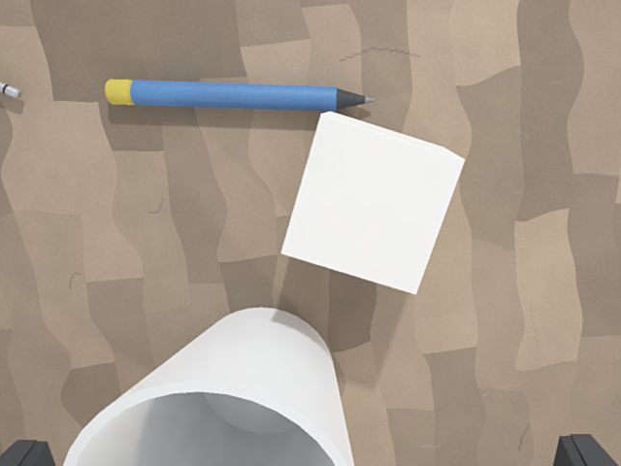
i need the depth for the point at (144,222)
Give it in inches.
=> 8.2 inches from the camera.
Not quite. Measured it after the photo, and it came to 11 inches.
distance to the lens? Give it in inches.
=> The answer is 11 inches.
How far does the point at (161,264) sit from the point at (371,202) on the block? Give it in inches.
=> 5.2 inches
